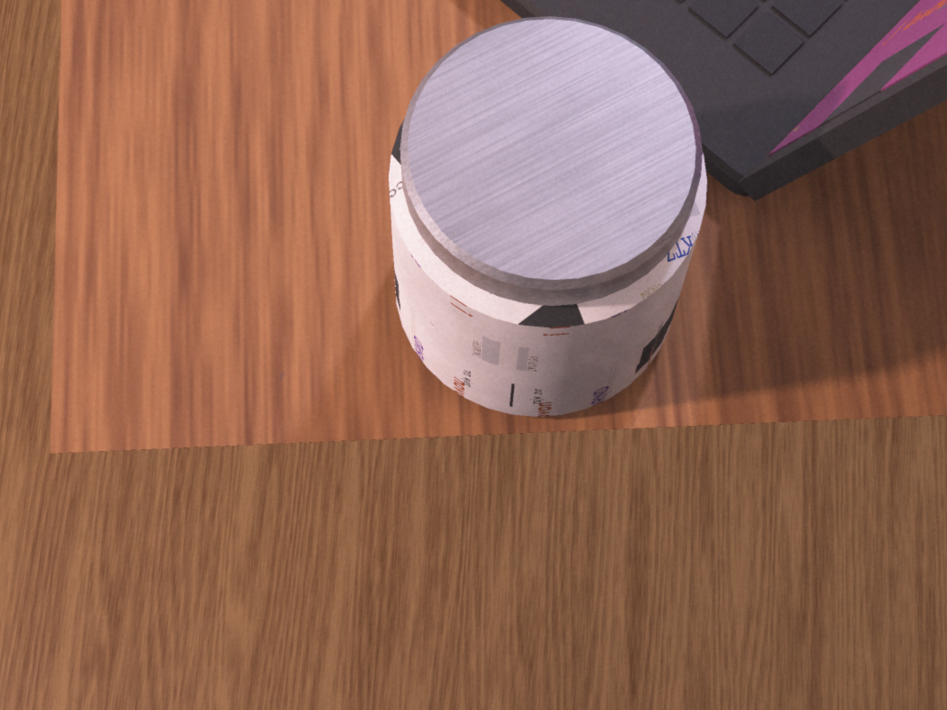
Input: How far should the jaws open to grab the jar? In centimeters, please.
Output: 8.4 centimeters
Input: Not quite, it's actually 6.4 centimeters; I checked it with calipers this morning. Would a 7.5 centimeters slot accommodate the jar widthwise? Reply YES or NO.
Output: YES
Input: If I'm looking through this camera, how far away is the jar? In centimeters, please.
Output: 38.7 centimeters
